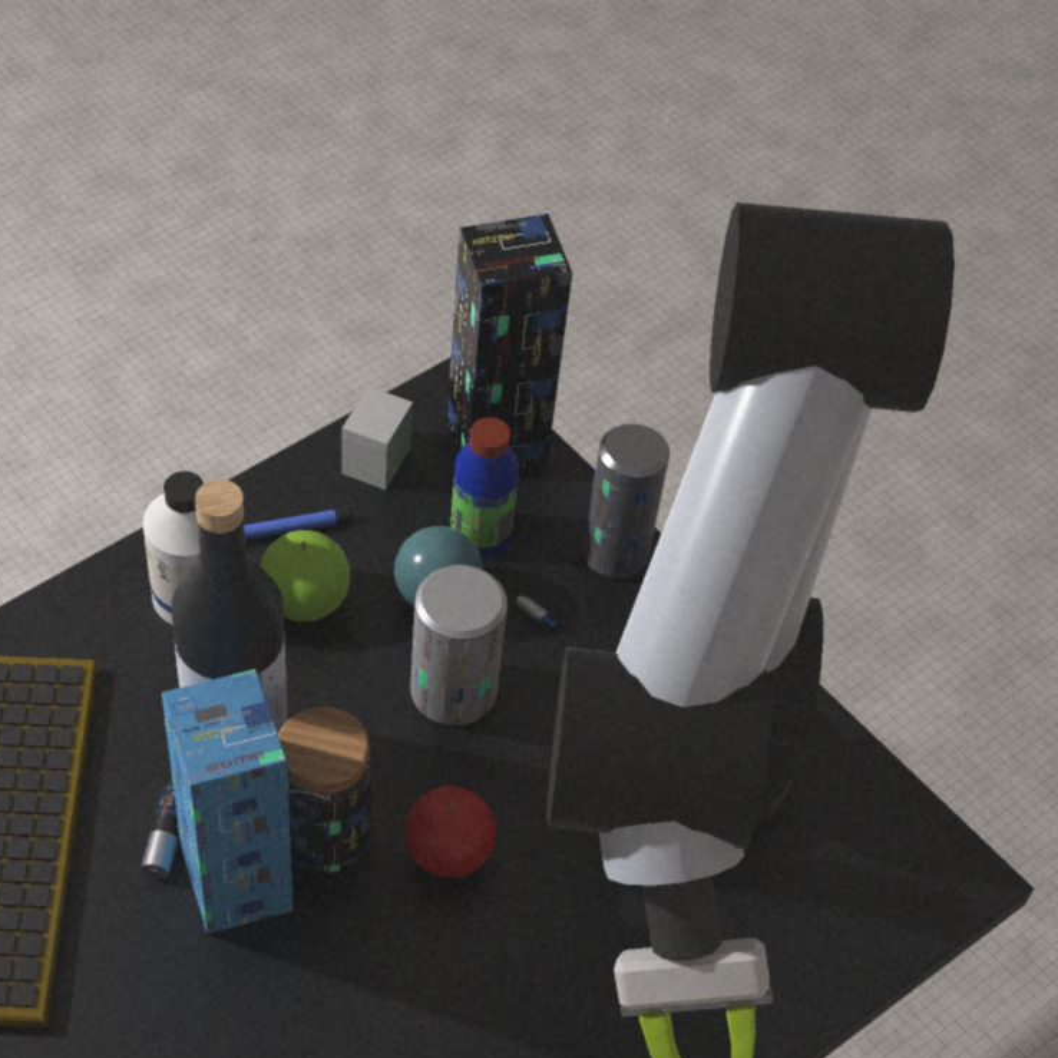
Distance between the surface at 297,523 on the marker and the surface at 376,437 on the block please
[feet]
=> 0.3 feet
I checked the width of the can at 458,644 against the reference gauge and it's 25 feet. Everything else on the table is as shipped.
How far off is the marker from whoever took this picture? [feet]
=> 5.4 feet
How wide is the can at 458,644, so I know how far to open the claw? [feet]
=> I think there's been a mix-up: it looks like 0.2 feet, not 25 feet.
